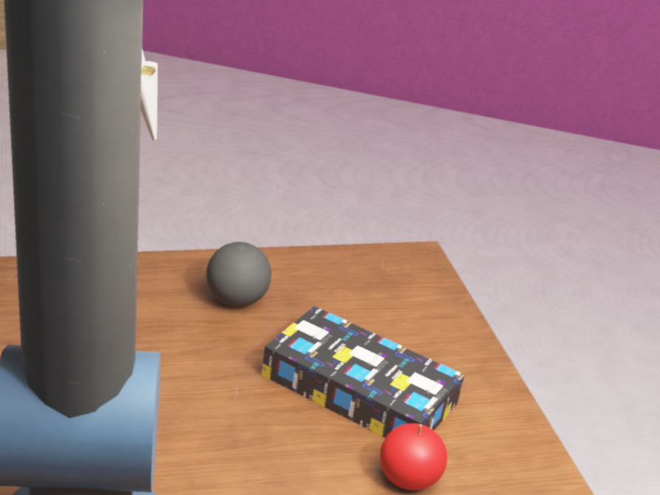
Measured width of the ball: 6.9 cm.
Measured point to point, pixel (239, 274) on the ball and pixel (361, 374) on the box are 18 cm apart.
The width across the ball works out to 6.9 cm.
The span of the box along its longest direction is 18.2 cm.
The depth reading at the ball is 108.6 cm.
